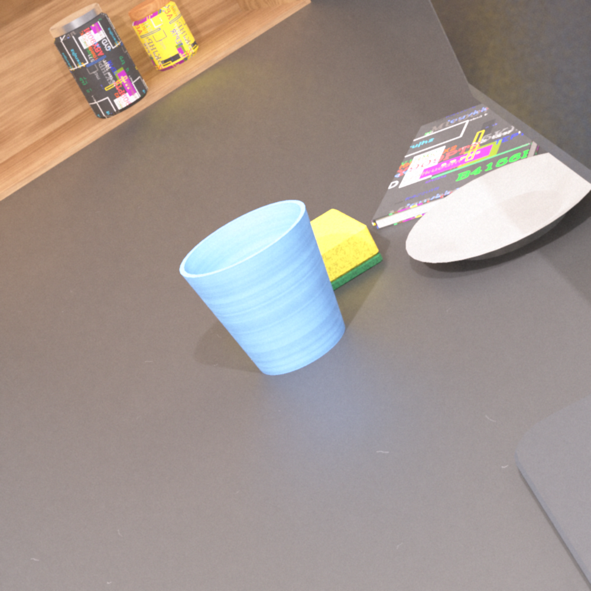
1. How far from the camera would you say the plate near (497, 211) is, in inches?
36.3 inches
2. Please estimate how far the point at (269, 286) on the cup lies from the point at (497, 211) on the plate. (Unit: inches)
7.4 inches
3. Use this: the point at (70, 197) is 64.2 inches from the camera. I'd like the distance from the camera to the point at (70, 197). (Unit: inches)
64.2 inches
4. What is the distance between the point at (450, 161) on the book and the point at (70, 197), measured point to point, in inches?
27.9 inches
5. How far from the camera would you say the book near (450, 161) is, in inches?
41 inches
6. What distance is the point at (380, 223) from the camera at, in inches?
39.9 inches
